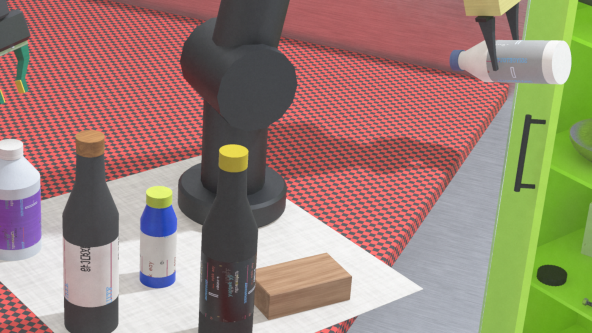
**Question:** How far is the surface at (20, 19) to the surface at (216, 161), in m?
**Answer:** 0.33

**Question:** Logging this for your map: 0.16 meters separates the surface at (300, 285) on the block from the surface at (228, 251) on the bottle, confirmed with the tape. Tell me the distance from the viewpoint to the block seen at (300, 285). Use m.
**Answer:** 1.57

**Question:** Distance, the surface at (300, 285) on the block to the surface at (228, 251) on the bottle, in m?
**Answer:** 0.16

